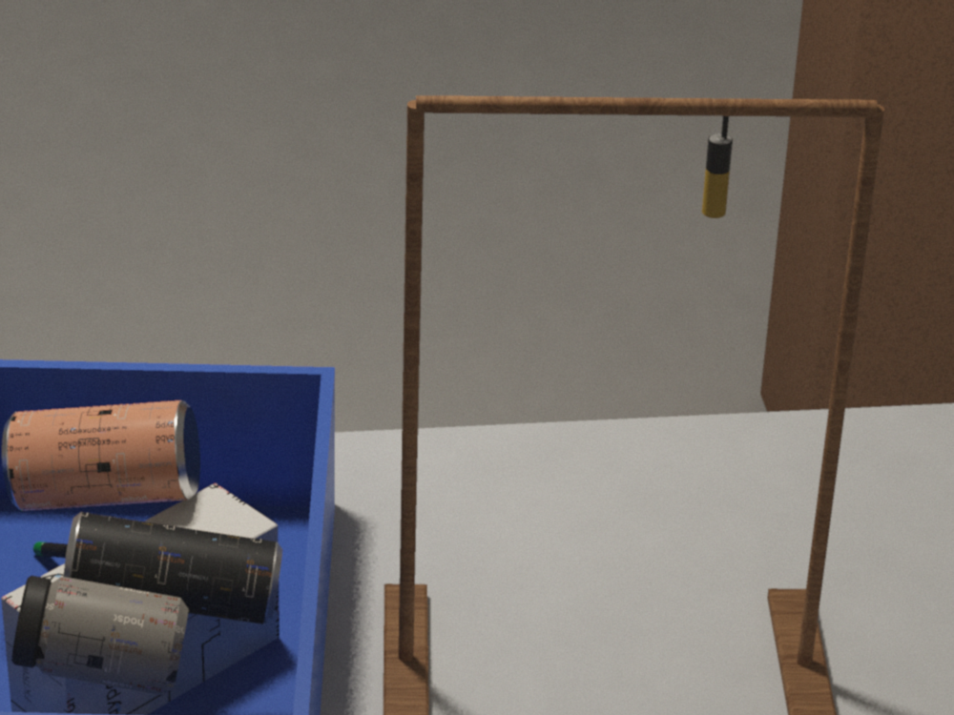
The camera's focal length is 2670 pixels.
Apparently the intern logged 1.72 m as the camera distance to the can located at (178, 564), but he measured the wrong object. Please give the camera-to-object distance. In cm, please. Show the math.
Actual size ≈ 13.3 cm
Endpoints: (67, 552), (277, 584)
Size in pixels = √((277 - 67)² + (584 - 552)²) = 212 px
Distance = focal length × actual size / size in pixels = 2670 × 13.3 / 212 = 167.5 cm
